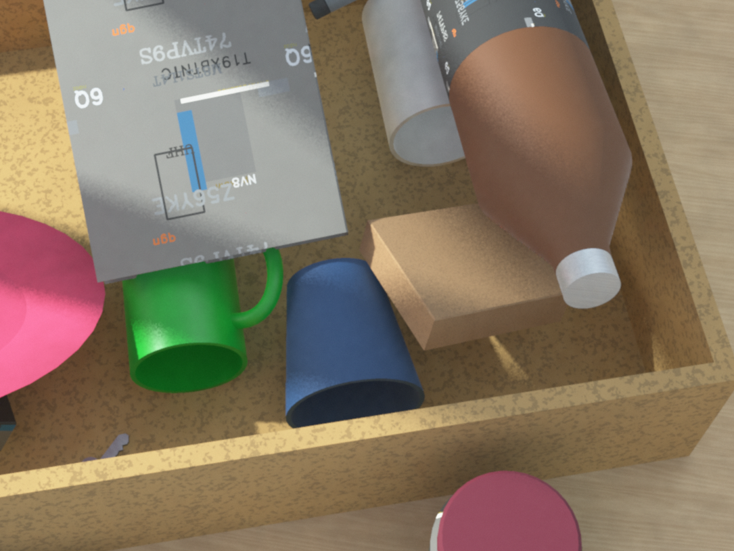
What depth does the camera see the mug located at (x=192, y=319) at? 0.716 meters.
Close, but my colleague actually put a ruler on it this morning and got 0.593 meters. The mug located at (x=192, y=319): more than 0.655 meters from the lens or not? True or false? False.
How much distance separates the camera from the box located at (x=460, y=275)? 0.591 meters.
